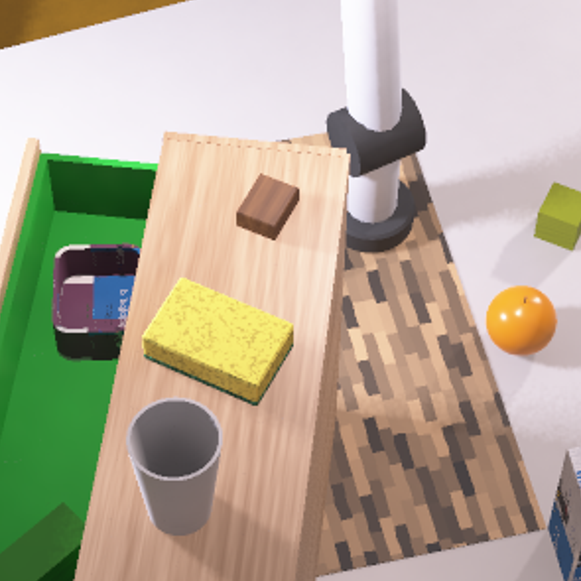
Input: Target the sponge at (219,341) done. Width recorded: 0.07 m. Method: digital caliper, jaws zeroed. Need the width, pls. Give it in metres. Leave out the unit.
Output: 0.07
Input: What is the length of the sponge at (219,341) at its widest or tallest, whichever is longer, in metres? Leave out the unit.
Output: 0.11
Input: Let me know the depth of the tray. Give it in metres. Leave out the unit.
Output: 1.71
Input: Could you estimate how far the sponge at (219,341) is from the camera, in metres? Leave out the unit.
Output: 1.53
